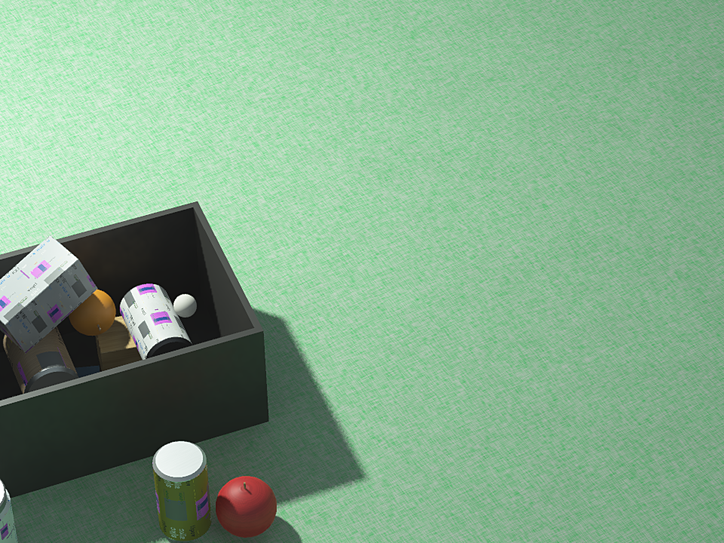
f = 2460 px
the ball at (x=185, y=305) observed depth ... 3.2 metres
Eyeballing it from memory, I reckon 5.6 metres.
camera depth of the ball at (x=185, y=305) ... 3.2 metres
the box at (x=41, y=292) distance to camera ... 3.1 metres
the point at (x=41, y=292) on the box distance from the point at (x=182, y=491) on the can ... 0.3 metres
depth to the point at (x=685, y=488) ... 3.1 metres
